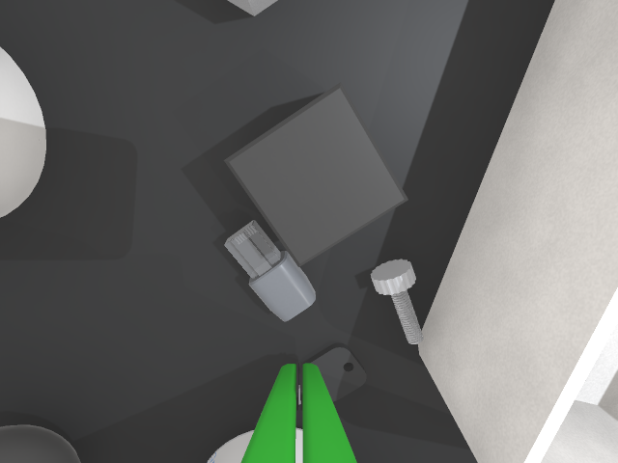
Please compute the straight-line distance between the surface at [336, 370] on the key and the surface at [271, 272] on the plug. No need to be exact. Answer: 5 cm
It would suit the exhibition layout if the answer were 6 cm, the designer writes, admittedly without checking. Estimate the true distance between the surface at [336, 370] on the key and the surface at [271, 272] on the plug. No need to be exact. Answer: 5 cm
